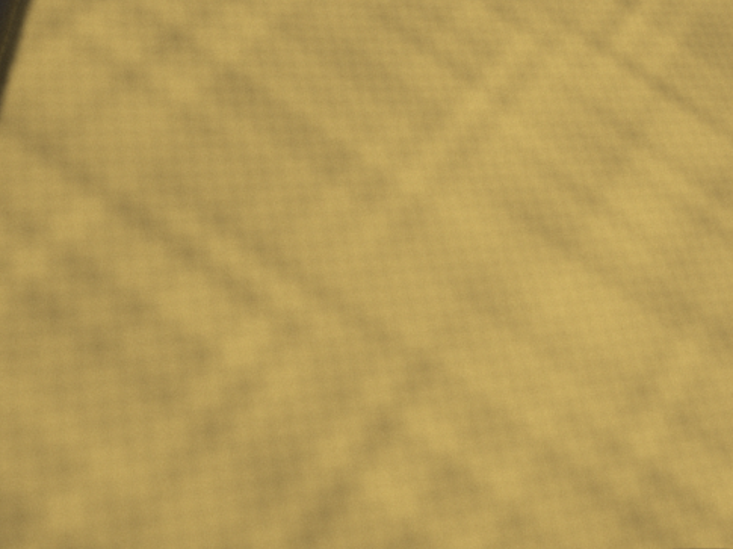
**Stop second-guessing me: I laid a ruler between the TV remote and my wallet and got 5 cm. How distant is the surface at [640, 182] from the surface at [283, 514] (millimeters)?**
about 69 mm

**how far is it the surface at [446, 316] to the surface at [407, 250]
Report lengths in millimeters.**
about 10 mm

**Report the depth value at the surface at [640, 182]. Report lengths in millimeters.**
about 126 mm

